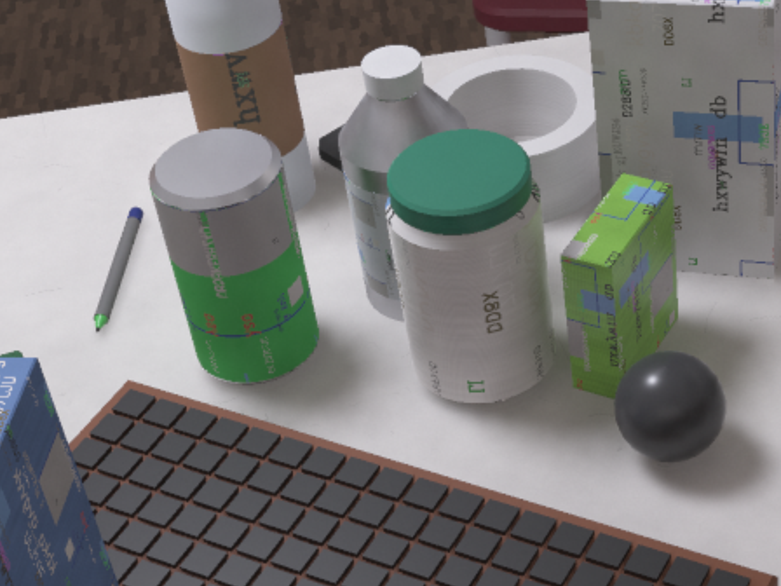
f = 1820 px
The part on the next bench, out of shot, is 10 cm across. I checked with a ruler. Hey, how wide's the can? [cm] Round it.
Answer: Roughly 6 cm.
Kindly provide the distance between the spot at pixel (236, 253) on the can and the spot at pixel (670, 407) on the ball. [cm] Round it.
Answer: Roughly 23 cm.
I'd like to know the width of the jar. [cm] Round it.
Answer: Roughly 7 cm.
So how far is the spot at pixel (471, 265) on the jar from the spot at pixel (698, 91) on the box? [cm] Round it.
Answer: Roughly 15 cm.
